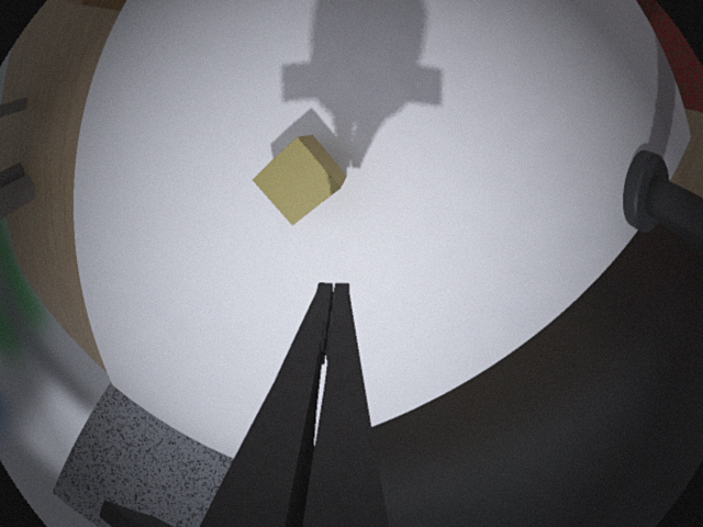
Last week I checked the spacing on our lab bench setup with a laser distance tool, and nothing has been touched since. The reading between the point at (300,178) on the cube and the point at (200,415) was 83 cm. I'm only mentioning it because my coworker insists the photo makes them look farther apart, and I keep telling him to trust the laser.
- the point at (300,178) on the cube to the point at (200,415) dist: 83 cm.
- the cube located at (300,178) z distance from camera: 17.4 cm.
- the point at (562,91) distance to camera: 14.4 cm.
